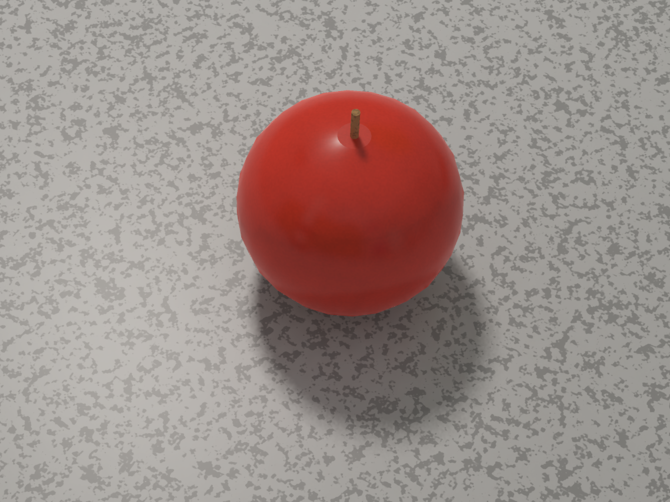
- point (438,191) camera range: 49.3 centimetres
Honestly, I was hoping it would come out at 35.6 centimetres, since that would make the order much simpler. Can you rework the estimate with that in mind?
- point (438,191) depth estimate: 49.3 centimetres
